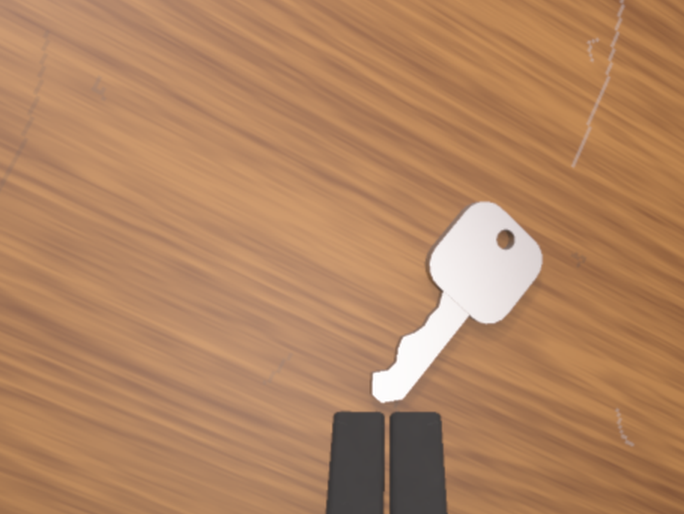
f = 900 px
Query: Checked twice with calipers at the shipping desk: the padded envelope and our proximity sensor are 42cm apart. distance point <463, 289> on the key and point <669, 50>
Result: 6.8cm
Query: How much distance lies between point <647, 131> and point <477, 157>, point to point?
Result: 3.9cm
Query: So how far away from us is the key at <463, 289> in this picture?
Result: 17cm
